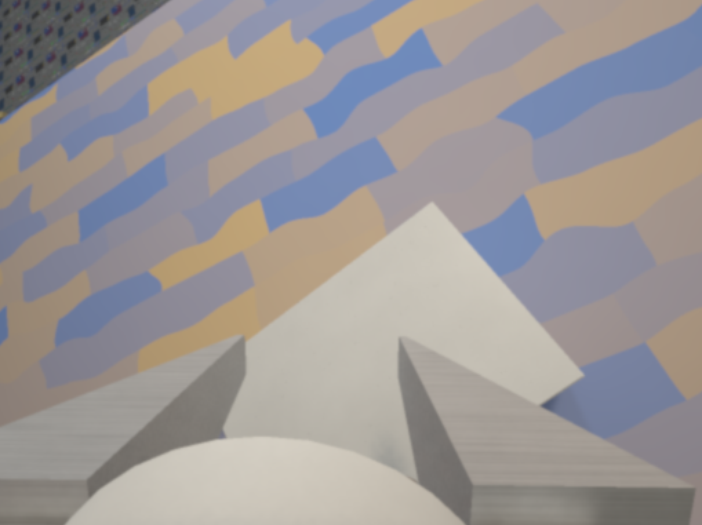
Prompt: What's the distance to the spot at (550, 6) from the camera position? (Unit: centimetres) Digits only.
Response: 31

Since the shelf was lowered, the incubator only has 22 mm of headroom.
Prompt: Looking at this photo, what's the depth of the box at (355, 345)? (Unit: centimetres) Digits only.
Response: 23.1

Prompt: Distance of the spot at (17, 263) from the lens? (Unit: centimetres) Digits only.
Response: 43.6

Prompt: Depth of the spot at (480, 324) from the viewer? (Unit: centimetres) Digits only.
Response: 21.2

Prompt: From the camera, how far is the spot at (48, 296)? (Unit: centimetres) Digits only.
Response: 40.5

